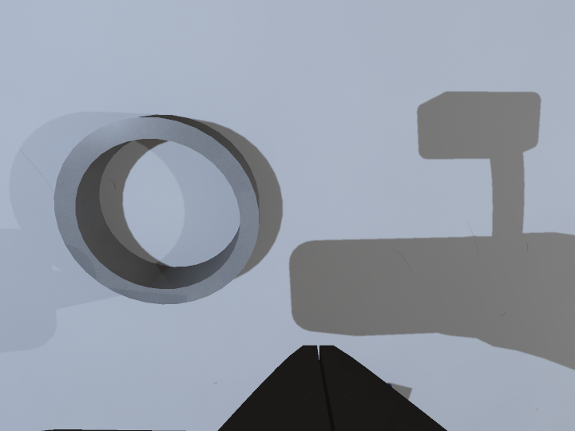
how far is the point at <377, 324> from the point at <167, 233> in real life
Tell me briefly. Estimated: 14.4 cm.
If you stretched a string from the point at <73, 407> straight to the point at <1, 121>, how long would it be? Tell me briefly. Roughly 18.4 cm.
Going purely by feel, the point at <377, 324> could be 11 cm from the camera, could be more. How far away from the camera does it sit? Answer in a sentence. That's 21.7 cm.
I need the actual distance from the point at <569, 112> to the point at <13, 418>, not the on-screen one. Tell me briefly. Estimated: 38.9 cm.
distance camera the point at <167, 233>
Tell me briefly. 18.5 cm from the camera.
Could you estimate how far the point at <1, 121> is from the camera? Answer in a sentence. The camera is 16 cm from the point at <1, 121>.
